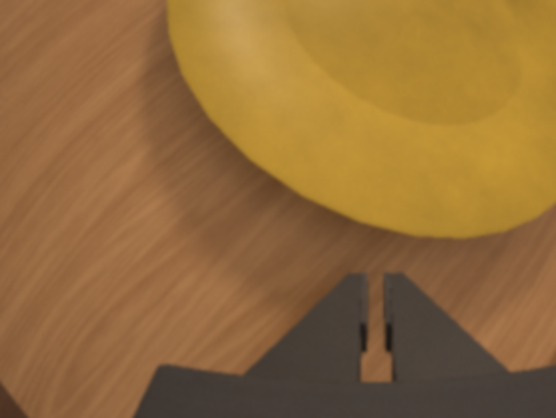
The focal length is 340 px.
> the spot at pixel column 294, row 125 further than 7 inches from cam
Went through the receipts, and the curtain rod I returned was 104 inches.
No
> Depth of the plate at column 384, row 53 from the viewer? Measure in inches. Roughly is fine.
6 inches
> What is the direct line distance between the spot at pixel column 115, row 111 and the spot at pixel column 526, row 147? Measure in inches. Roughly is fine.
8 inches
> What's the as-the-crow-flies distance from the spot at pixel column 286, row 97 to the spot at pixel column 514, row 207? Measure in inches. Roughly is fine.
5 inches
